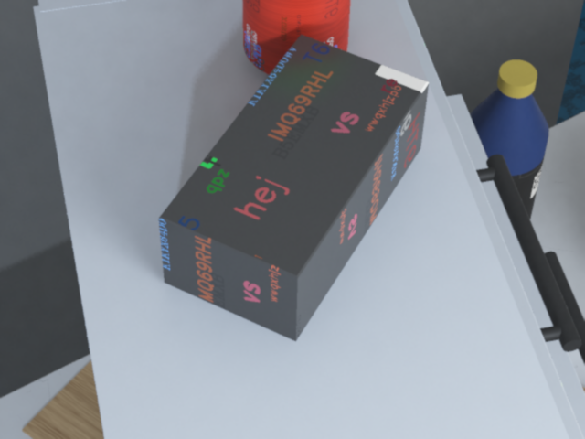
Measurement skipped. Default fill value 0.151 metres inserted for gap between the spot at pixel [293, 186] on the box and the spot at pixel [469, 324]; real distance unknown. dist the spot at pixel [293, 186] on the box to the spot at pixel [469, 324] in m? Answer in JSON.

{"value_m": 0.111}

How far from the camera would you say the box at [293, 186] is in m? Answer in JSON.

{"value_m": 0.708}

